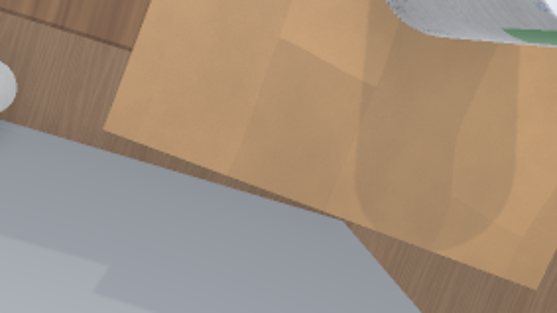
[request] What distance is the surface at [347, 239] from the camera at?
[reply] 100.4 cm
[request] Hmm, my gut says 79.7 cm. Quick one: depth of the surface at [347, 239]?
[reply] 100.4 cm
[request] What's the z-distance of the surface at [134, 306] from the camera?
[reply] 53.7 cm
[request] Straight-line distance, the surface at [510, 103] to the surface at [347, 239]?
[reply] 71.5 cm
